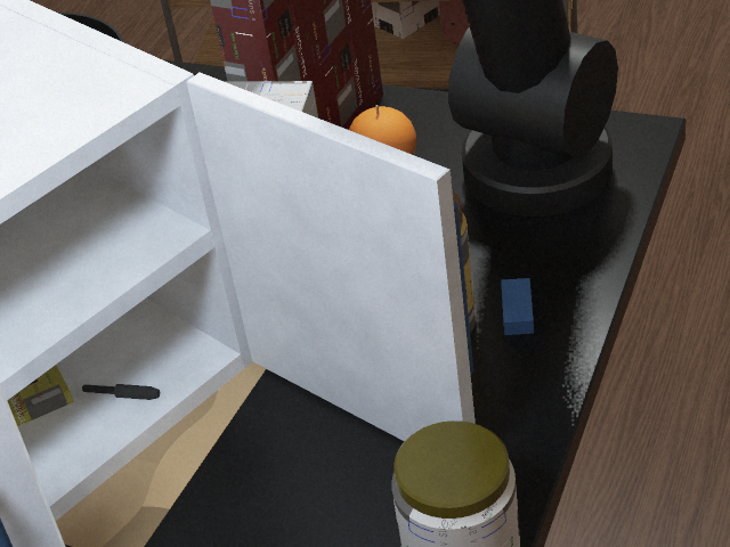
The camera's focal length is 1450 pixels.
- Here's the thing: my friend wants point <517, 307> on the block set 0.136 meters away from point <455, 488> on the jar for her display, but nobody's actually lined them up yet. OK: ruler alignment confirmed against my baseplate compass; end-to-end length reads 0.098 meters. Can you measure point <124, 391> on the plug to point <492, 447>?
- 0.34 meters
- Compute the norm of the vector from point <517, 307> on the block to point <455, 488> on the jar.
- 0.283 meters
